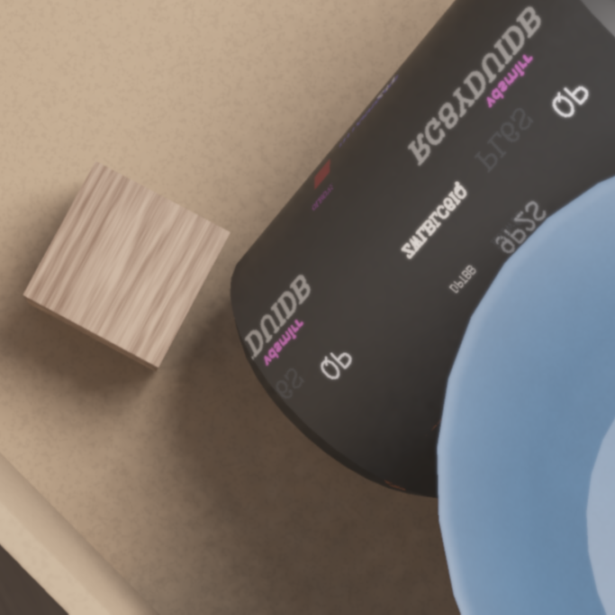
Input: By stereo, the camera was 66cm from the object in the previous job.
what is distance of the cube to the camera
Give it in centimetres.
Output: 58.3cm.
